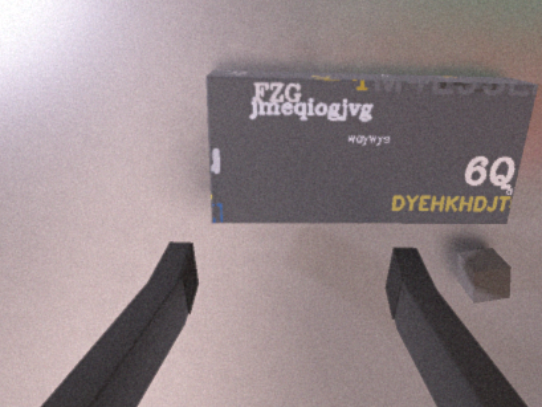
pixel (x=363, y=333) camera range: 233 millimeters.
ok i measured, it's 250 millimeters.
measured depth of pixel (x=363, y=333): 250 millimeters.
